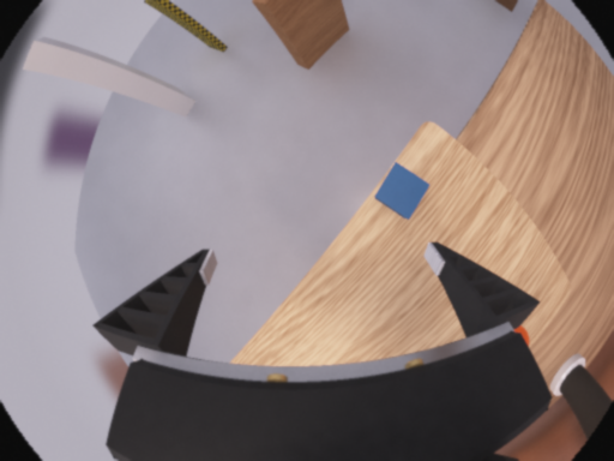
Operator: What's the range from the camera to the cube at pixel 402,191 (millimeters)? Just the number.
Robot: 187
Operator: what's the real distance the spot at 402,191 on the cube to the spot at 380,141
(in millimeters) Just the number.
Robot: 1004
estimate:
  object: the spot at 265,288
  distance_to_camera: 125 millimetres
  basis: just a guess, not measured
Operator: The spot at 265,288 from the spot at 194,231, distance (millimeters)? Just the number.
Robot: 702
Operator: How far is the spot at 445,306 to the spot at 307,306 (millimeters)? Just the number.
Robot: 175
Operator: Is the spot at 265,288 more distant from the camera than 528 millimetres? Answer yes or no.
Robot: yes
